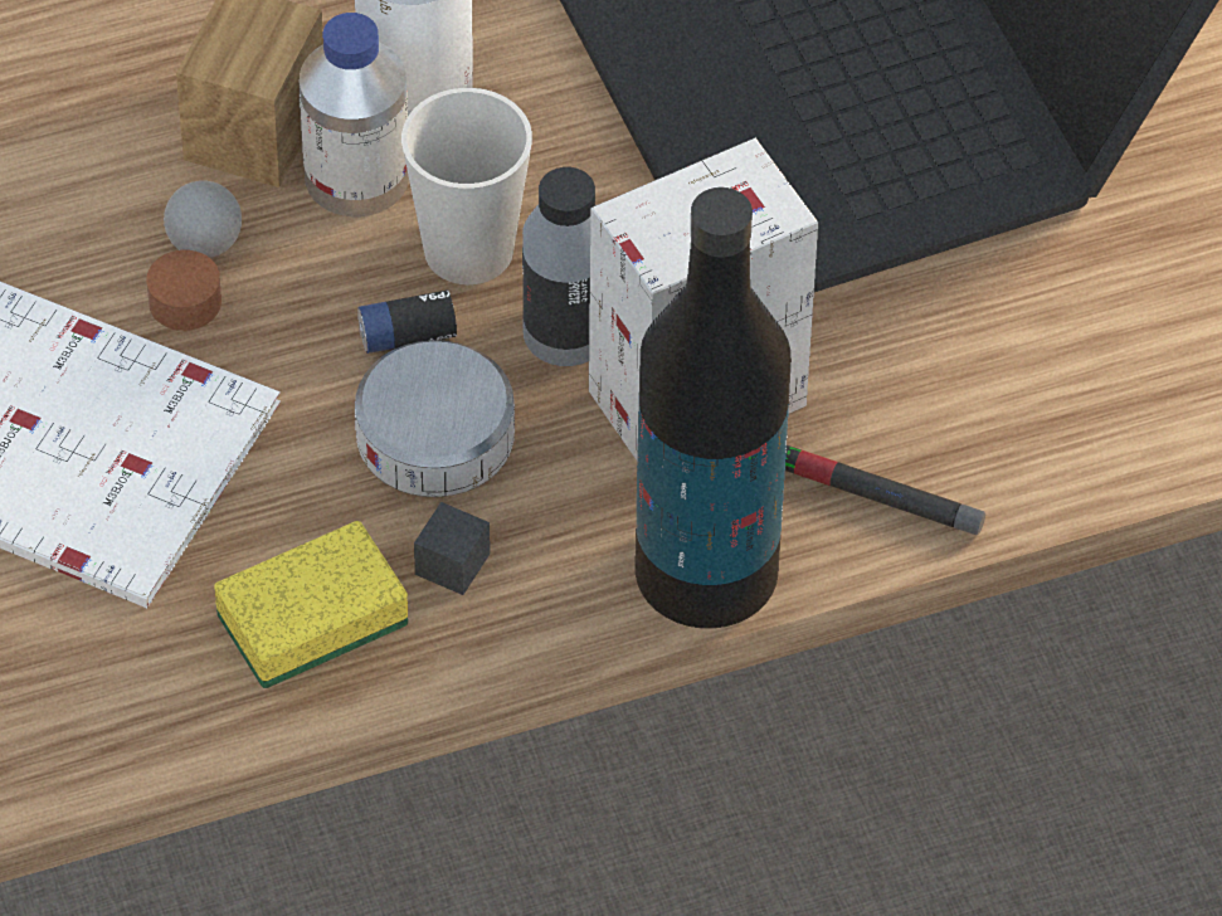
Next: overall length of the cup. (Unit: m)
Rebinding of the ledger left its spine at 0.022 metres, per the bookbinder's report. 0.11
